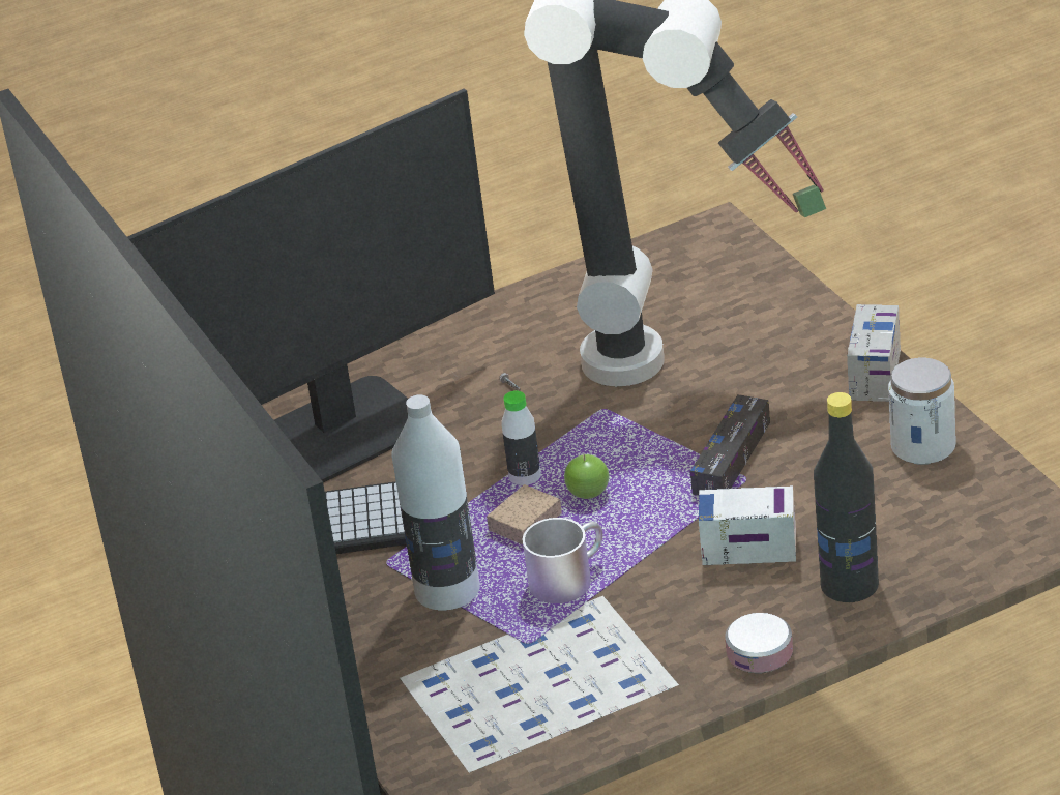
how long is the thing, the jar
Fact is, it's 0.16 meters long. Along its longest axis, the jar measures 0.16 meters.
